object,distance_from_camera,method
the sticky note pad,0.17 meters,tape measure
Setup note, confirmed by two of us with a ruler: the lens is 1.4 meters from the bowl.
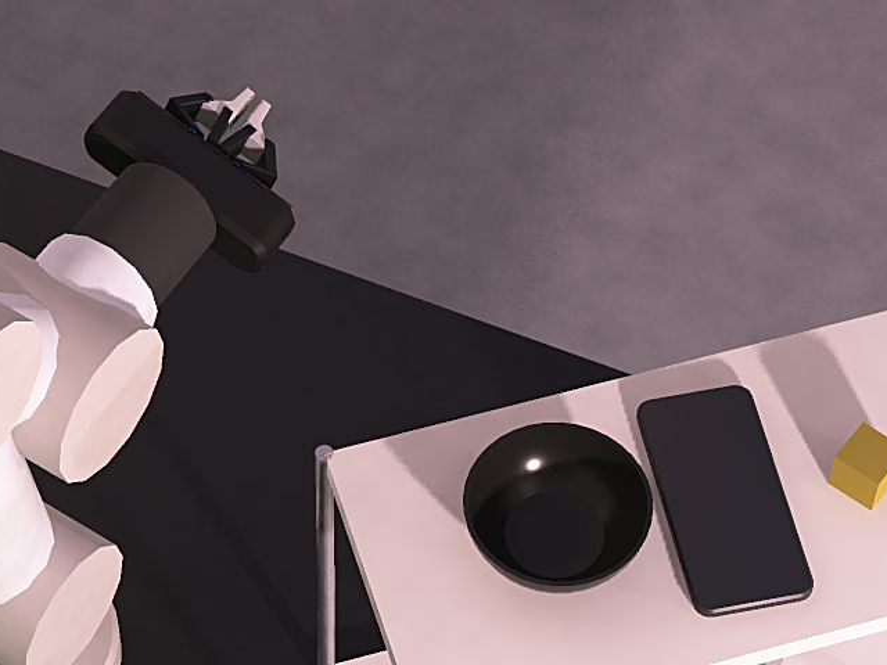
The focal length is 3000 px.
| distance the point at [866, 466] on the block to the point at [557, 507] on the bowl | 0.14 meters |
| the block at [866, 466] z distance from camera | 1.39 meters |
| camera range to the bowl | 1.4 meters |
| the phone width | 0.06 meters |
